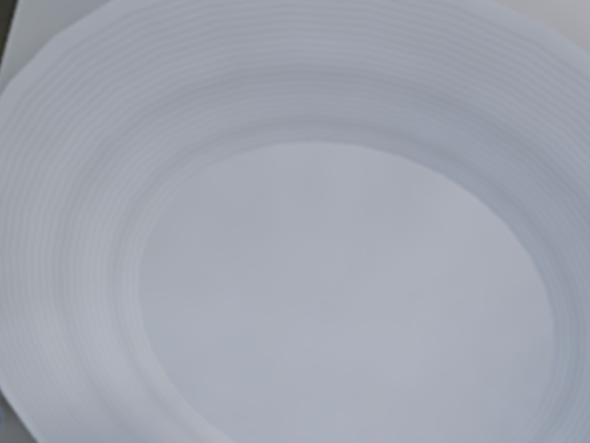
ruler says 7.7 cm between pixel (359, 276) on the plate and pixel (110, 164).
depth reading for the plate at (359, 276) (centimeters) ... 21.3
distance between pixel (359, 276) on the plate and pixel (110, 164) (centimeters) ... 7.7
